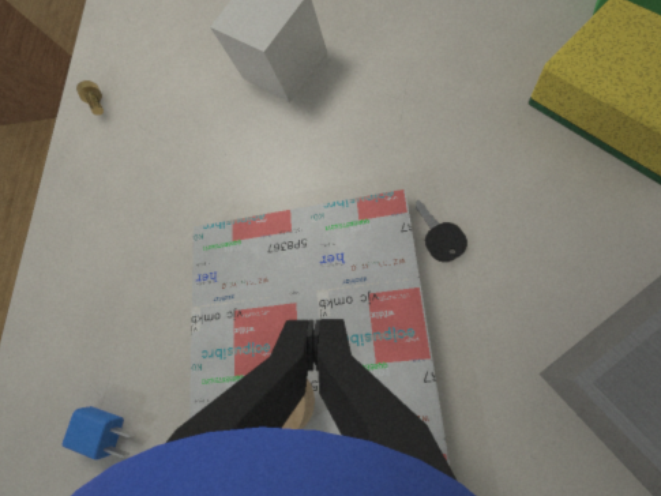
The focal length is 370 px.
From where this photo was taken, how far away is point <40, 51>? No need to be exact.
approx. 54 inches
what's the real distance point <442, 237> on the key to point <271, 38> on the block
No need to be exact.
approx. 7 inches
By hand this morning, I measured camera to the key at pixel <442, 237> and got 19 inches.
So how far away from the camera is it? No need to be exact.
19 inches
